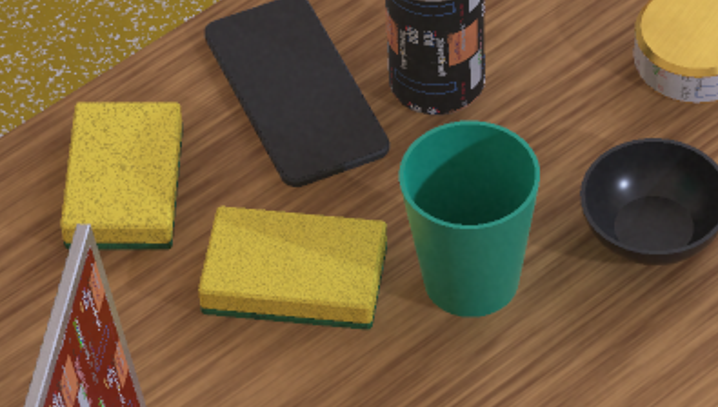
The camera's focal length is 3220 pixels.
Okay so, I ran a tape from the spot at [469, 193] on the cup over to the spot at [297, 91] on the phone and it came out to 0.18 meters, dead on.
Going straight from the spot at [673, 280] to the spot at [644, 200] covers 0.07 meters.
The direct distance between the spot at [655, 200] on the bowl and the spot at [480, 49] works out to 0.16 meters.
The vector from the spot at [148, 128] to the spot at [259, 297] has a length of 0.17 meters.
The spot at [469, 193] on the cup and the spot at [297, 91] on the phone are 0.18 meters apart.
